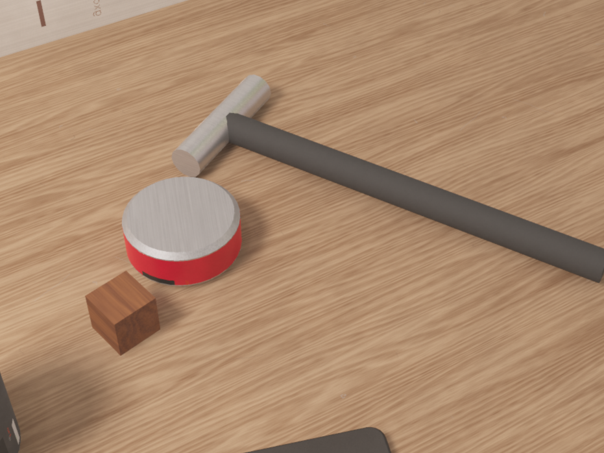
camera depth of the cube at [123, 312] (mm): 673
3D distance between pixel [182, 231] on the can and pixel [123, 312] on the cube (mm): 80
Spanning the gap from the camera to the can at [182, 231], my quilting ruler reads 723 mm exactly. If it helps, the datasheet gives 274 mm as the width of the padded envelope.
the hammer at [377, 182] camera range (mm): 778
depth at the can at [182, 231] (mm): 723
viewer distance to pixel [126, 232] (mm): 726
